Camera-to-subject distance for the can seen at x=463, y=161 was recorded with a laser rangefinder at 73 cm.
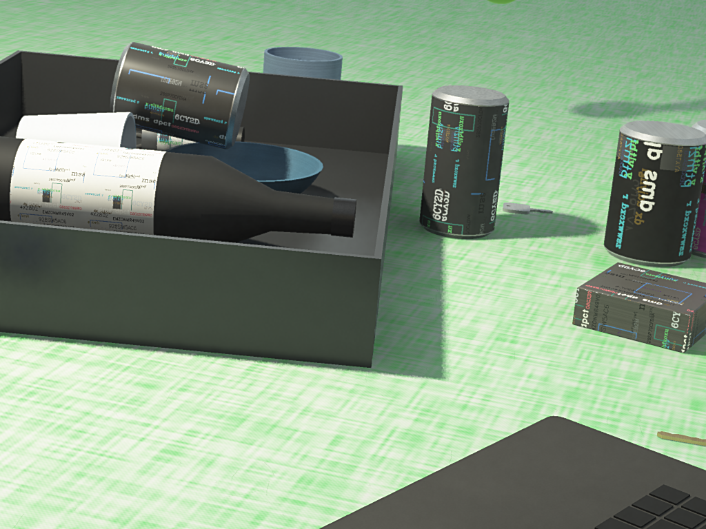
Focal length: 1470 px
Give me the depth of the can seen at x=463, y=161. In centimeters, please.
Using the given value, 73 cm.
